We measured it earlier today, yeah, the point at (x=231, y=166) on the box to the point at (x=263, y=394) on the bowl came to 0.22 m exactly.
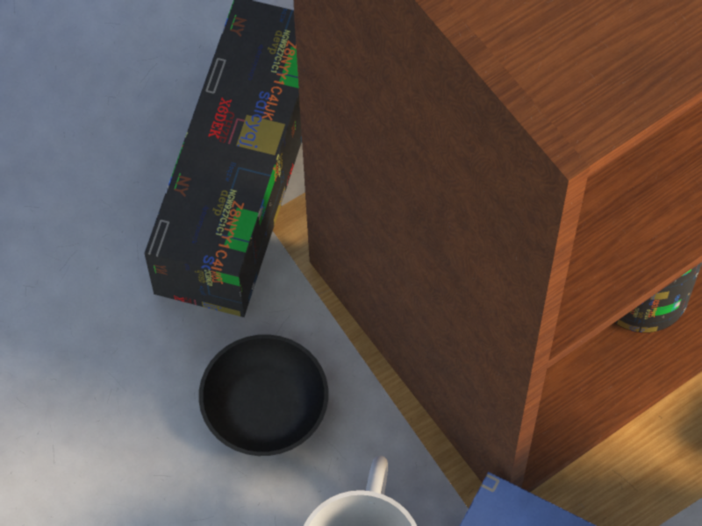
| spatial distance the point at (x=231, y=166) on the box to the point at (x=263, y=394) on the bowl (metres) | 0.22 |
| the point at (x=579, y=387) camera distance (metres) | 1.99 |
